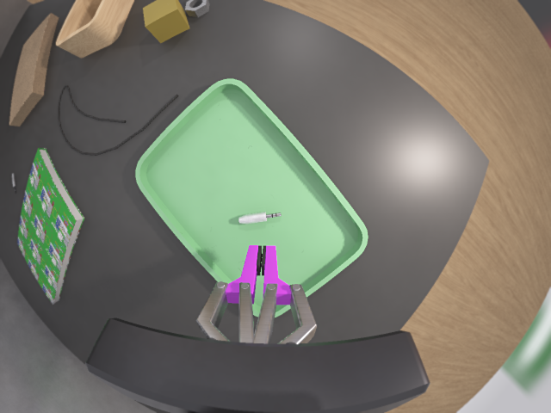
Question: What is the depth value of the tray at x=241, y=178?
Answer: approximately 195 millimeters

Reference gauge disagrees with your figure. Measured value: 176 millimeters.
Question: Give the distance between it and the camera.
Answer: 176 millimeters

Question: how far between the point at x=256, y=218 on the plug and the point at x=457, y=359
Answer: approximately 2121 millimeters

